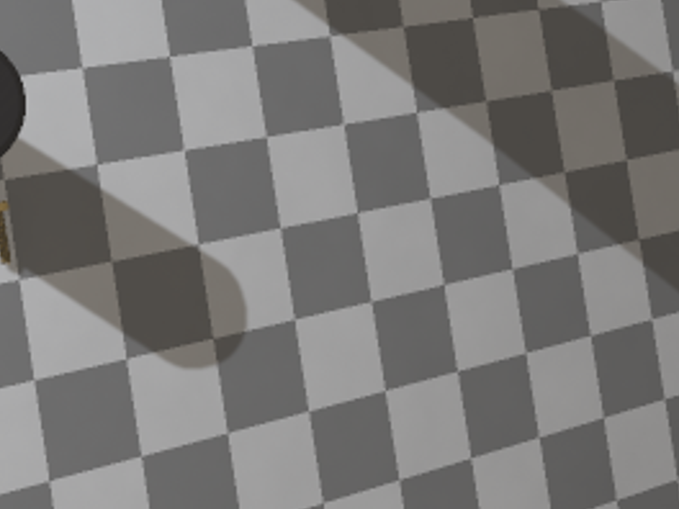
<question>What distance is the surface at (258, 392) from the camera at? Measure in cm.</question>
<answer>60.1 centimetres.</answer>
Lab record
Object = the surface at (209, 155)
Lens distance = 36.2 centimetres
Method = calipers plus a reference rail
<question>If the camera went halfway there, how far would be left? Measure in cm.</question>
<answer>18.1 centimetres.</answer>
